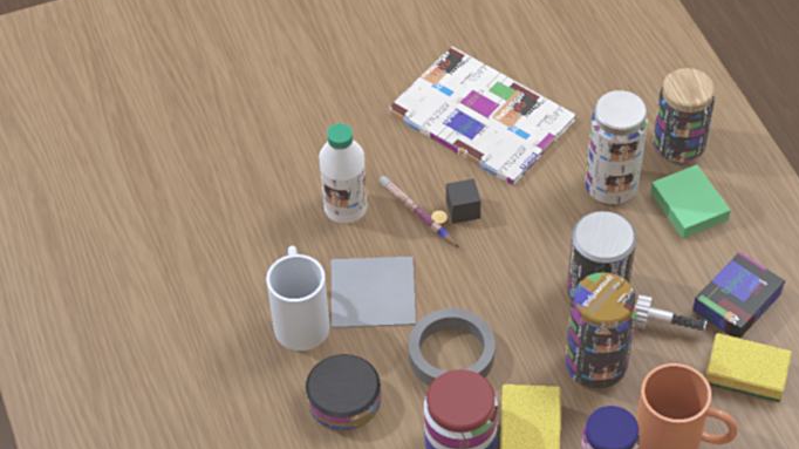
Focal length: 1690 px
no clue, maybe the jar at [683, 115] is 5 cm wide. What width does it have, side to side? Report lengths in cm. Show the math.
Depth ≈ 207.2 cm
Edge pixels: (658, 110), (710, 119)
Size in the image = √((710 − 658)² + (119 − 110)²) = 53 px
True size = depth × size in the image / focal length = 207.2 × 53 / 1690 = 6.5 cm
